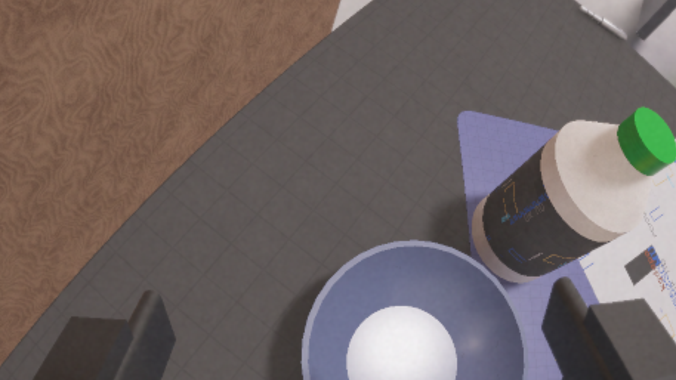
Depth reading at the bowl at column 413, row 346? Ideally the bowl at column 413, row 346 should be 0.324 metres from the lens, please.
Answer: About 0.241 metres.
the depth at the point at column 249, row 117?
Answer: Estimated at 0.288 metres.
